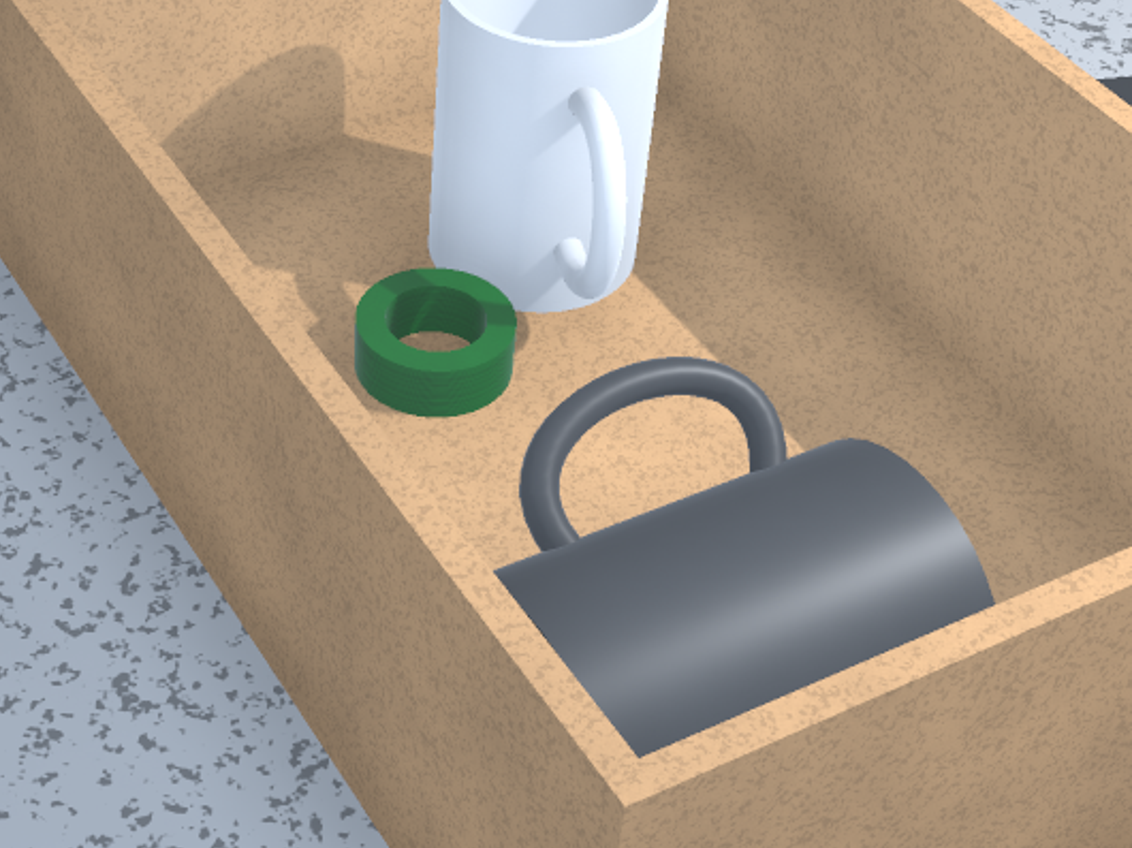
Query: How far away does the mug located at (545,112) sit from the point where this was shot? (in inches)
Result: roughly 27.2 inches
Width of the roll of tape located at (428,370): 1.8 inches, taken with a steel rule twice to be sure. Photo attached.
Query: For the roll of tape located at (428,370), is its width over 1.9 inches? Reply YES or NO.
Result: NO
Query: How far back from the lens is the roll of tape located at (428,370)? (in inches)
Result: roughly 25.6 inches
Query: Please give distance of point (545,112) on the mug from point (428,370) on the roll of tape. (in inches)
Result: roughly 3.2 inches
